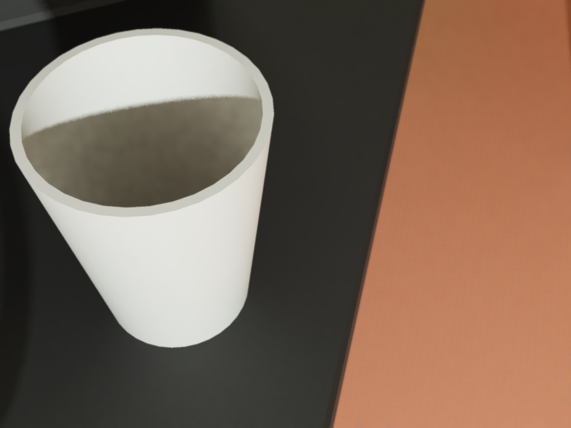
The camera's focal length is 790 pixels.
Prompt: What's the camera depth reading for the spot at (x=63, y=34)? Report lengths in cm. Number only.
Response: 37.5

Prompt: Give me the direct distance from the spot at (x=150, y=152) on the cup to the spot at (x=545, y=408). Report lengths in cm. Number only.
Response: 82.1

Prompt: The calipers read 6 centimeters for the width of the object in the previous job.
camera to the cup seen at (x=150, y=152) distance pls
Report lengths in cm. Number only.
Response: 27.1

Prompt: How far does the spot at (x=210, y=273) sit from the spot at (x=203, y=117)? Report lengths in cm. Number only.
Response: 5.4

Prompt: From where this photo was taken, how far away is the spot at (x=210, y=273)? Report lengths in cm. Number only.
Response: 23.5

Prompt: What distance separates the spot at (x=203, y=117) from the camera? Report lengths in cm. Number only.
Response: 25.8

